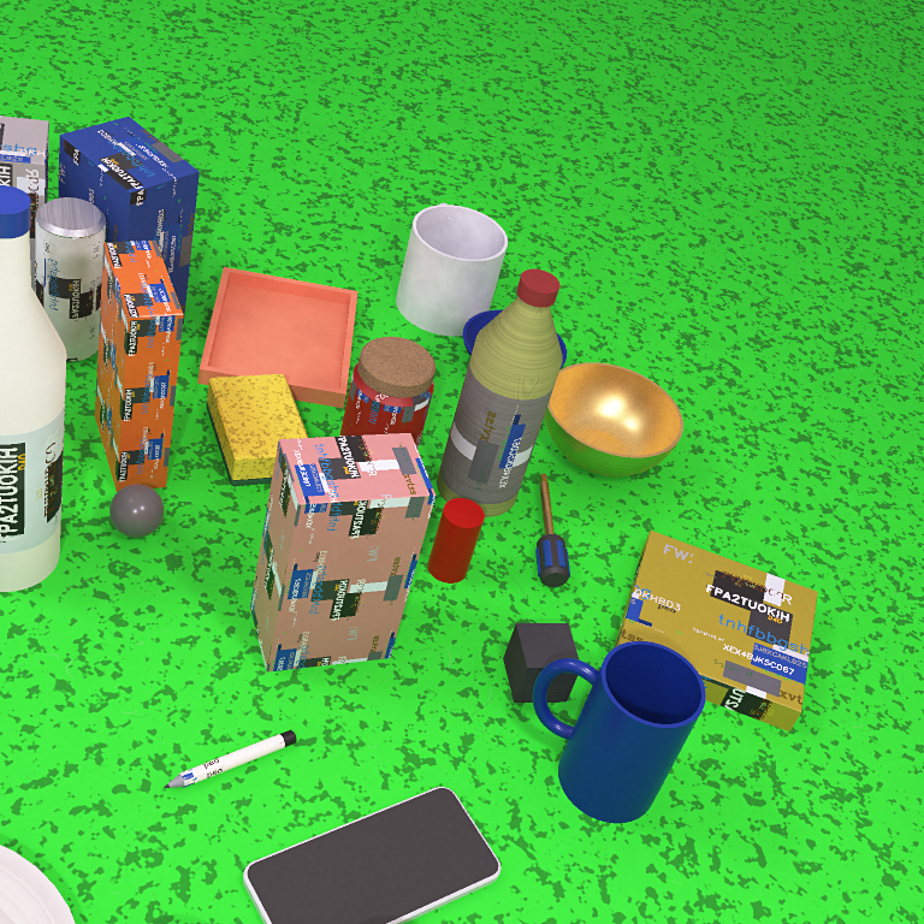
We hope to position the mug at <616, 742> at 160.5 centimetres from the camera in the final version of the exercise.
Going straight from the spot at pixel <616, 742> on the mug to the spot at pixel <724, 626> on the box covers 21.2 centimetres.
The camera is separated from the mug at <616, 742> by 90.3 centimetres.
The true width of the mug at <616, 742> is 10.5 centimetres.
